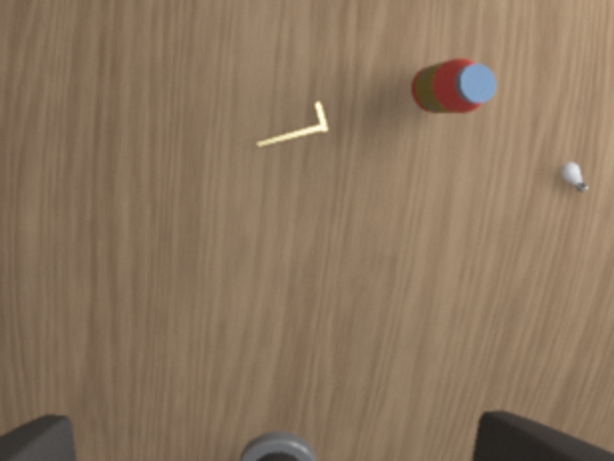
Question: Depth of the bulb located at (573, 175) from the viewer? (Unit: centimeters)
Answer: ~50.8 cm.

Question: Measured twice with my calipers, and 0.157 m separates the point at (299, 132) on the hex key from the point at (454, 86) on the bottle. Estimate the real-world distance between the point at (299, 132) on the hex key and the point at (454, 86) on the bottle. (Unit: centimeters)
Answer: 15.7 cm.

